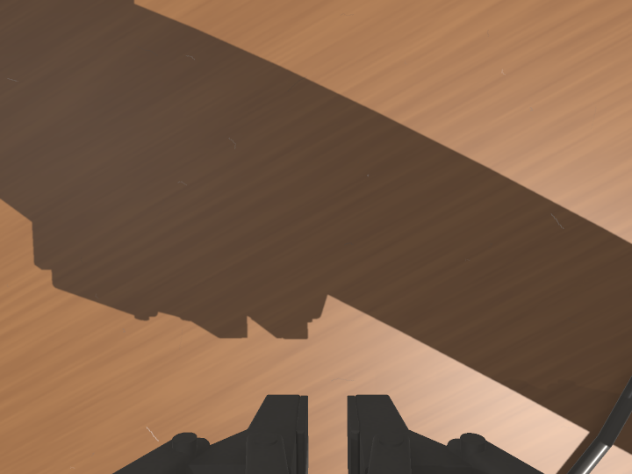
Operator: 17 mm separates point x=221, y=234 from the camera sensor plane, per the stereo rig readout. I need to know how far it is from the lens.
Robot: 17 mm can't be right. It looks like about 16.9 cm.
